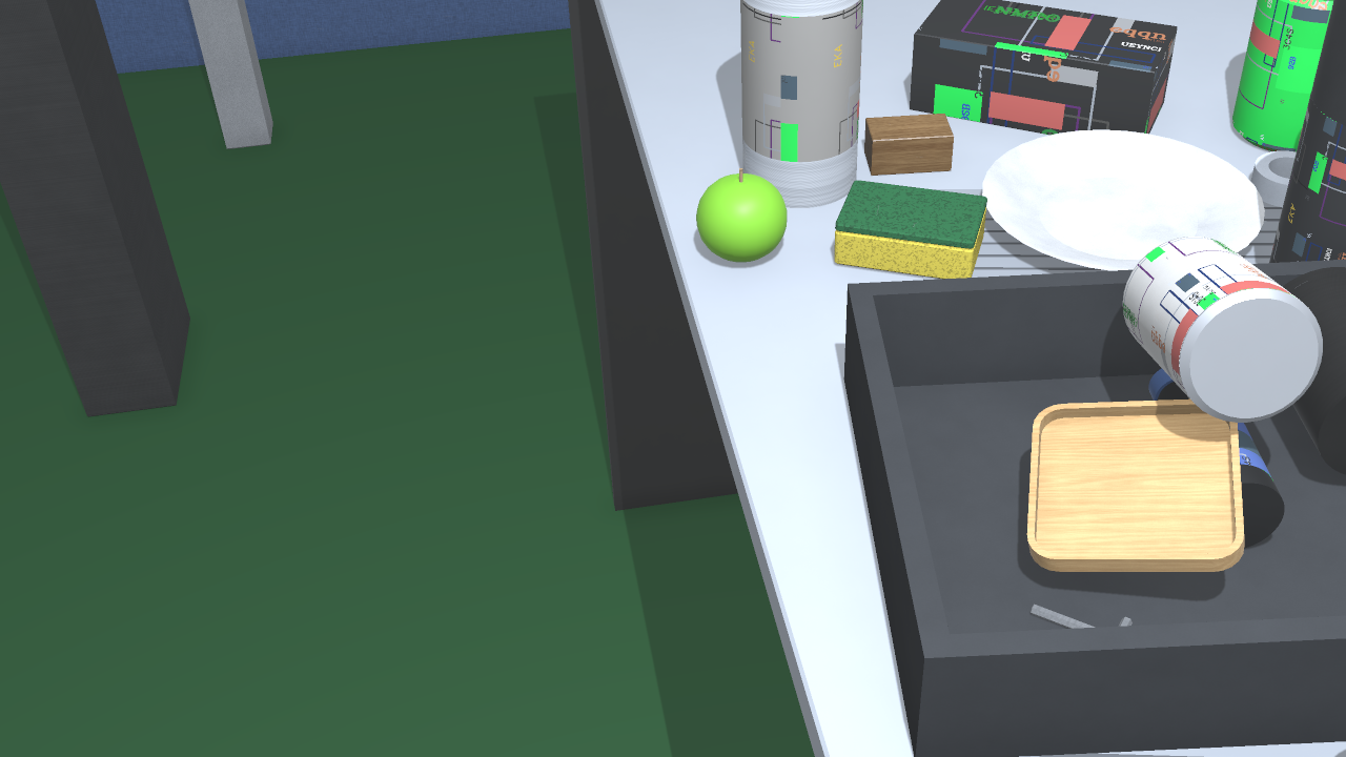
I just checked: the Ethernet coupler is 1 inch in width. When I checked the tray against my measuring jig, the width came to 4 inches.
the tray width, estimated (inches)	4
